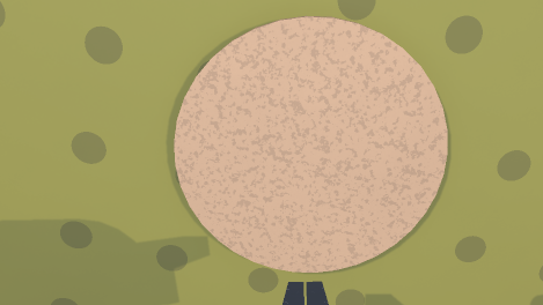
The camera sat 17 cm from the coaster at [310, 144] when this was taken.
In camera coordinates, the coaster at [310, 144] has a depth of 17 cm.
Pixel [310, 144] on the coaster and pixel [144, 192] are 7 cm apart.
